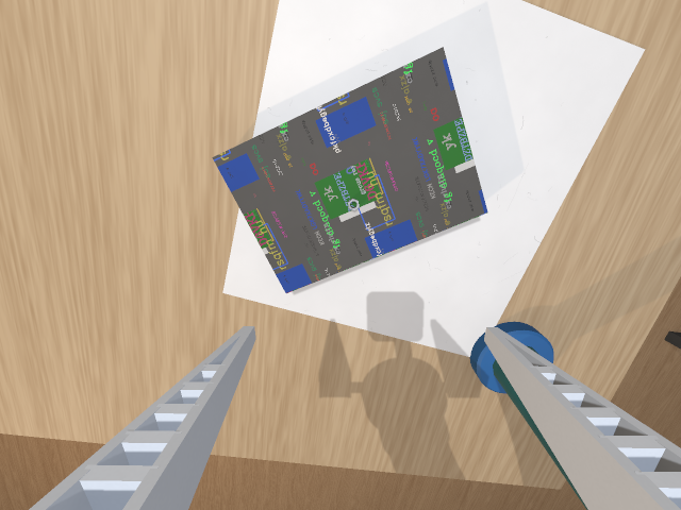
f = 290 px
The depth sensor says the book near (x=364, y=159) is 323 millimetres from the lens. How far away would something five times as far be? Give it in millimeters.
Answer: It works out to 1615 millimetres.
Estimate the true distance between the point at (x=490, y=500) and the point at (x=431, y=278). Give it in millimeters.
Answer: I get 2757 millimetres.
